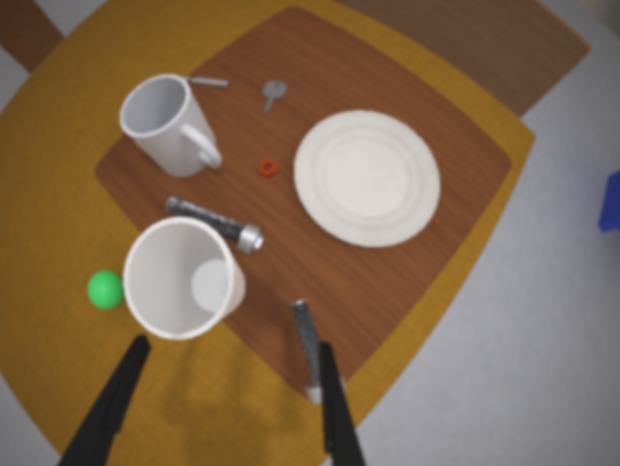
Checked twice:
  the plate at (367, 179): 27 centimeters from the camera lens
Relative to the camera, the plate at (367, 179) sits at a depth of 27 centimeters.
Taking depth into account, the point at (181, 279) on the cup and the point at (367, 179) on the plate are 18 centimeters apart.
